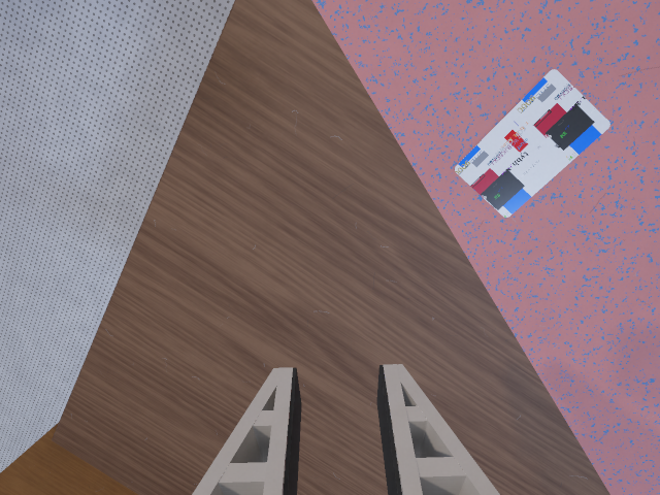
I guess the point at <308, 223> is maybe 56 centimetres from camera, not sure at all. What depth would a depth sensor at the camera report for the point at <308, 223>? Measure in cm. About 30.2 centimetres.
